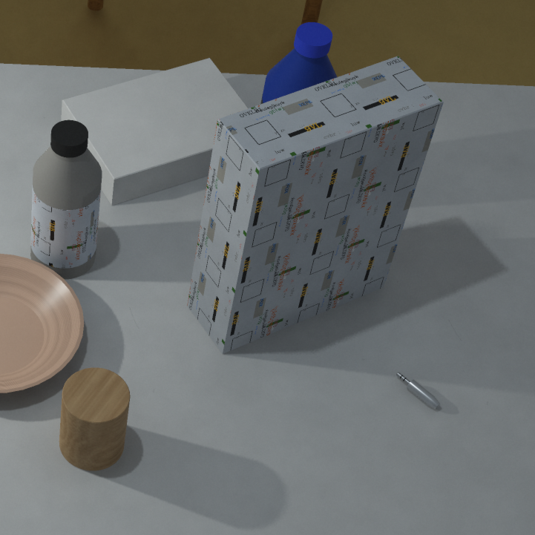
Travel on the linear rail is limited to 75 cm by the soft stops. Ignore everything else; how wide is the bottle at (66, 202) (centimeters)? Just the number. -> 5.6
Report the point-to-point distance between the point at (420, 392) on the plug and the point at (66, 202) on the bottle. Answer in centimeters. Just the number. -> 32.9
